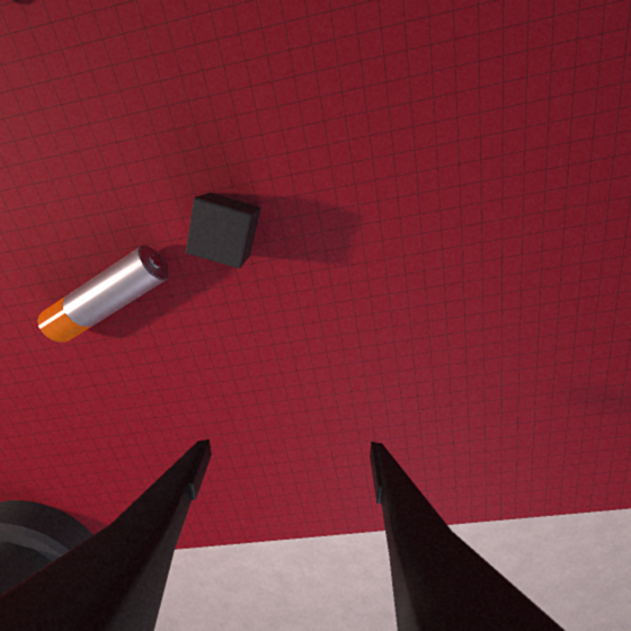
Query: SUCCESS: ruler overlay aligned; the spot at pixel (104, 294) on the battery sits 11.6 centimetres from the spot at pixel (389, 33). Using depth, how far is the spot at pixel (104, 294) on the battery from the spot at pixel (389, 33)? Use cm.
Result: 11.6 centimetres
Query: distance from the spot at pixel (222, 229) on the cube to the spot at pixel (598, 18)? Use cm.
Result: 11.6 centimetres
